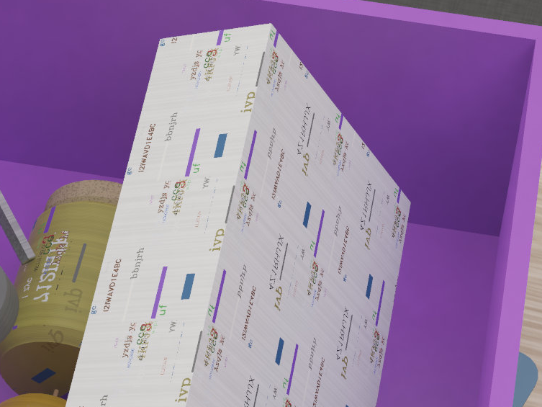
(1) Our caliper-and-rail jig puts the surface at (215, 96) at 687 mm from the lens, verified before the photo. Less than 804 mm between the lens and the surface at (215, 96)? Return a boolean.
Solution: true
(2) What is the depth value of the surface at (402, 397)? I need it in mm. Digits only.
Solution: 807
